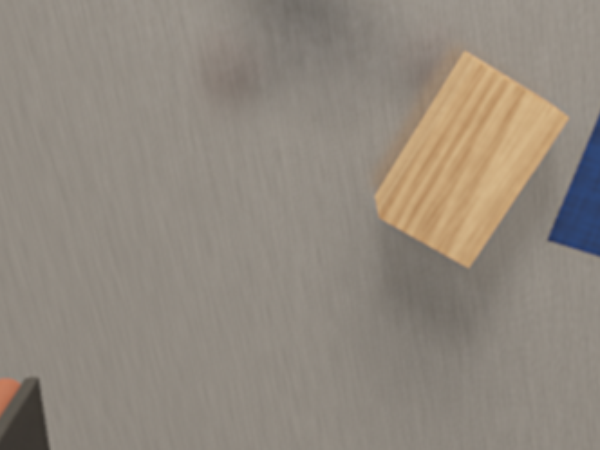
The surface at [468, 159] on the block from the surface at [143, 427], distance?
13.6 cm.
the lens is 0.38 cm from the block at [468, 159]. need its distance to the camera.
I think there's been a mix-up: it looks like 24.1 cm, not 0.38 cm.
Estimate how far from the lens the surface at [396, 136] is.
26.2 cm.
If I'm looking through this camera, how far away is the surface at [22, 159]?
26.7 cm.
